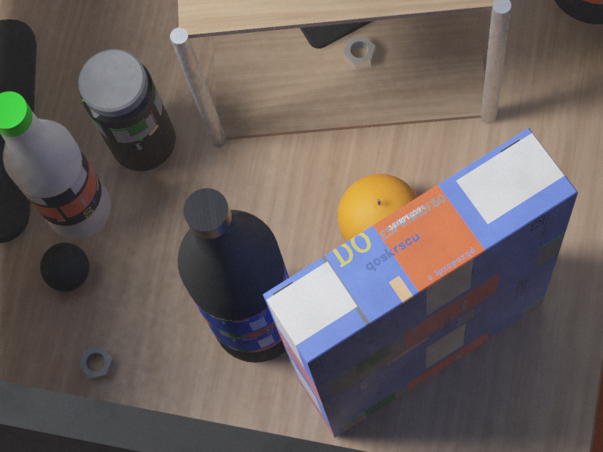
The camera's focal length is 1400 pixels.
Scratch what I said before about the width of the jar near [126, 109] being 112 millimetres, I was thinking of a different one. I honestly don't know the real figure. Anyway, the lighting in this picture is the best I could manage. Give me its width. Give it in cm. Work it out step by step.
Depth ≈ 116.4 cm
Endpoints: (95, 125), (159, 94)
Size in pixels = sqrt((159 - 95)^2 + (125 - 94)^2) = 71 px
Actual size = depth * size in pixels / focal length = 116.4 * 71 / 1400 = 5.9 cm
